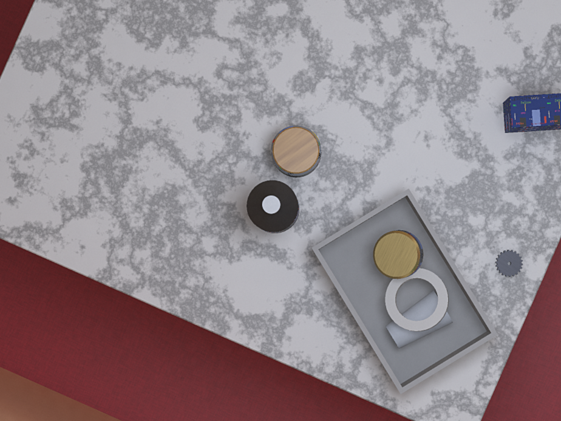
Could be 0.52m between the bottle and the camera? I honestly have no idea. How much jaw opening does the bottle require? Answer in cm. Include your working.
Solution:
Distance from the camera ~ 409.7 cm
Edge pixels: (254, 187), (292, 225)
Size in the image = sqrt((292 - 254)**2 + (225 - 187)**2) = 54 px
Focal length ~ 2400 px
Physical size = distance from the camera * size in the image / focal length = 409.7 * 54 / 2400 = 9.2 cm
